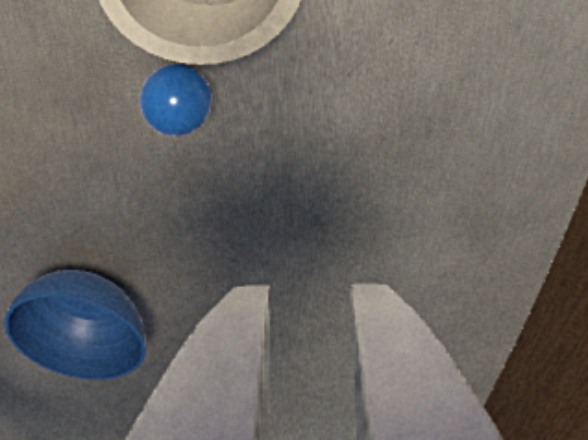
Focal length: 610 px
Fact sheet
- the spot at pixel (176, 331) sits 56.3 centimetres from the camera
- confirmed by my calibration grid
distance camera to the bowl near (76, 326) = 53.9 centimetres.
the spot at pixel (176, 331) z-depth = 56.3 centimetres.
